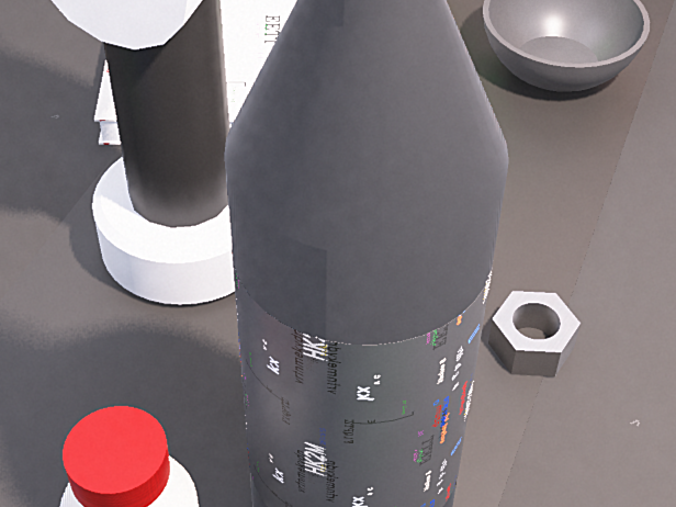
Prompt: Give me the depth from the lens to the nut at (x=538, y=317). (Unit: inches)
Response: 19.9

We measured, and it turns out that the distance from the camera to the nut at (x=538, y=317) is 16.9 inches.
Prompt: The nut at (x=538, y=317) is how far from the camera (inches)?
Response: 16.9

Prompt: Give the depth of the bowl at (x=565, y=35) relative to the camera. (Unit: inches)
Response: 21.6

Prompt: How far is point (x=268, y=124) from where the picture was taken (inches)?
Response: 9.6

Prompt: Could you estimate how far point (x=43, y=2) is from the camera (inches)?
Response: 22.4

